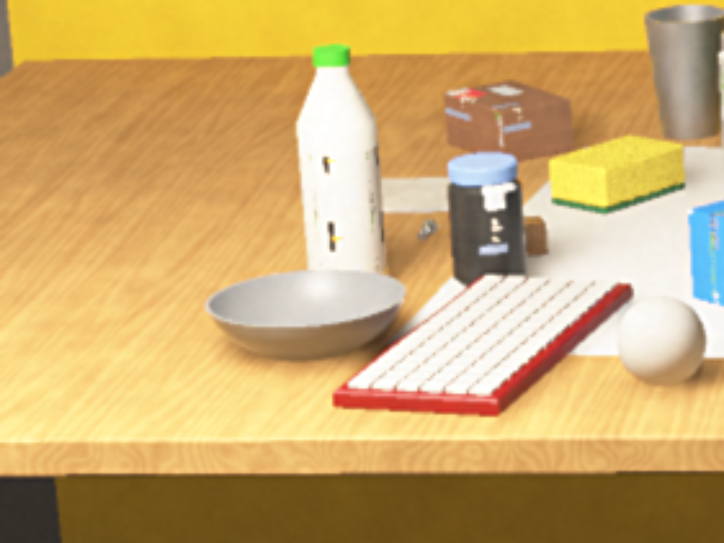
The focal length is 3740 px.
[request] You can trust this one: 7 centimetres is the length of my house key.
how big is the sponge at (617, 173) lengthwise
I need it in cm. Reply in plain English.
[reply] The span of the sponge at (617, 173) along its longest direction is 12 centimetres.
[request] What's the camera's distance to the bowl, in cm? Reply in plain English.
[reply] Along the camera's viewing axis, the bowl is 294 centimetres out.
